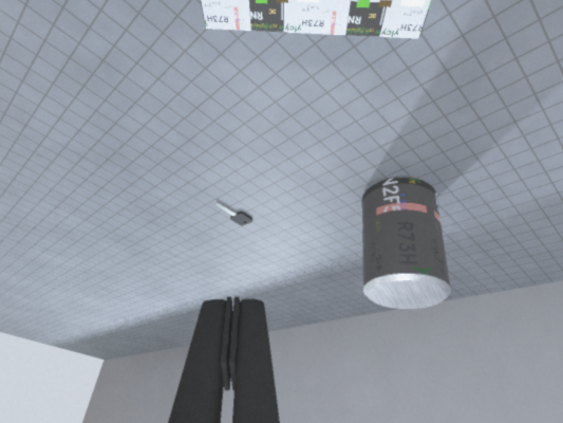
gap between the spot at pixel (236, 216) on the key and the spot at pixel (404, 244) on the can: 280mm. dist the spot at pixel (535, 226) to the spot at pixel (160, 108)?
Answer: 547mm
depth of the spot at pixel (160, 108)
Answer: 449mm
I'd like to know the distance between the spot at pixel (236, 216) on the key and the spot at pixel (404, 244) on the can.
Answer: 280mm
